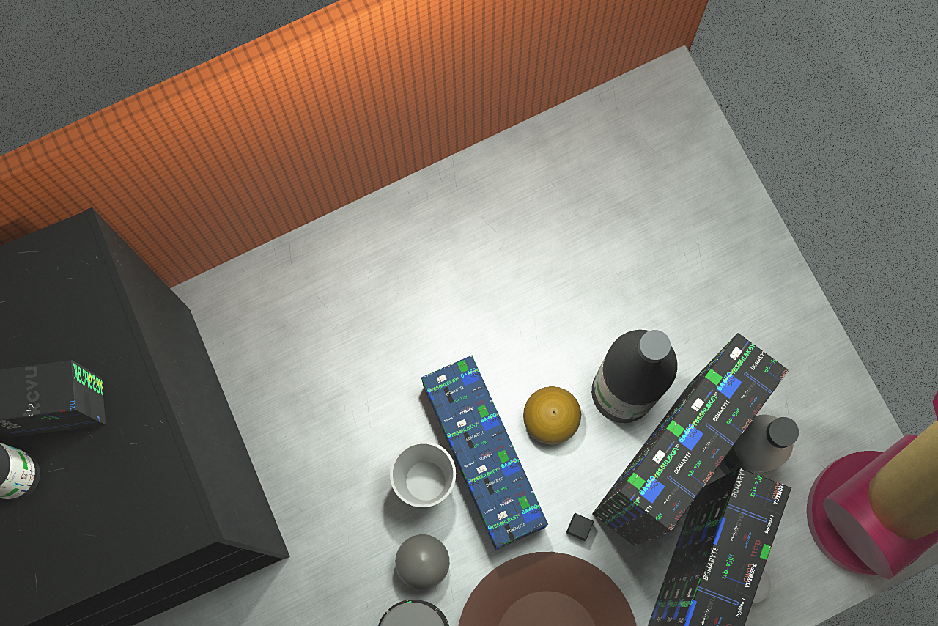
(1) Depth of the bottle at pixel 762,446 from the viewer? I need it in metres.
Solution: It's roughly 1.47 meters from the lens.
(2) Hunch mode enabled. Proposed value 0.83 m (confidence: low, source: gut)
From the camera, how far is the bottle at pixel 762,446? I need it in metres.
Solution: Close to 1.47 meters.
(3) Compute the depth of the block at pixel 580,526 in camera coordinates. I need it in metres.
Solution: The depth is 1.61 meters.
